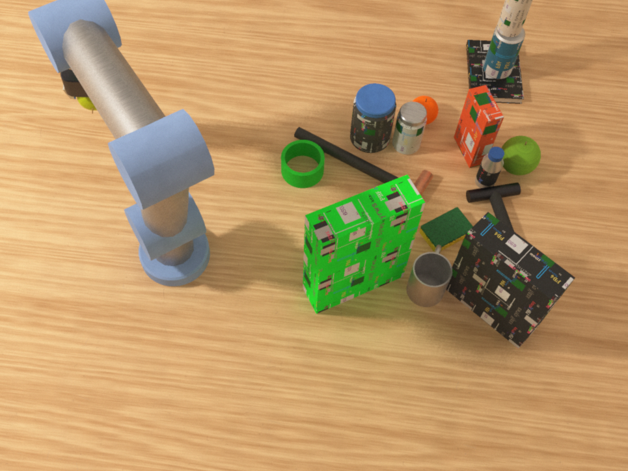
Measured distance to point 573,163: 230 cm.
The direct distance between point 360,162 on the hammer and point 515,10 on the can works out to 62 cm.
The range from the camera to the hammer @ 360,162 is 224 cm.
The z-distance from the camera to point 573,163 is 230 cm.
